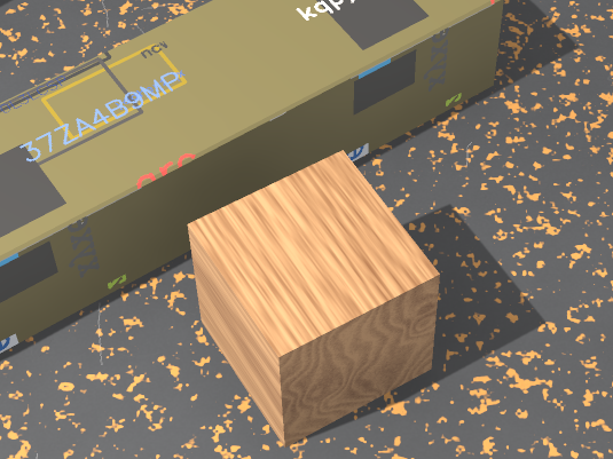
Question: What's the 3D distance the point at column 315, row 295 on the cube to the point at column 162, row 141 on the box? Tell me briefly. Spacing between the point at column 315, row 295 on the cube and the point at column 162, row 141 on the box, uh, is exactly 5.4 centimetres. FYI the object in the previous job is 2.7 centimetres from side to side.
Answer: Straight line: 5.4 centimetres.

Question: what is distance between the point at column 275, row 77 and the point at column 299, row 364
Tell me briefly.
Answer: Straight line: 7.2 centimetres.

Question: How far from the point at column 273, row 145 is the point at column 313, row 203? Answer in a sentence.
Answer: It comes to 3.2 centimetres.

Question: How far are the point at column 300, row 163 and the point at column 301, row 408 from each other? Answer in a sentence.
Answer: I get 6.5 centimetres.

